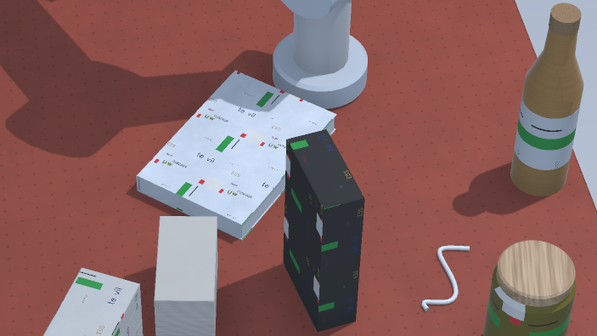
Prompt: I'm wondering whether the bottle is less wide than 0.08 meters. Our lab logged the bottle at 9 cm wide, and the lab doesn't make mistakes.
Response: No

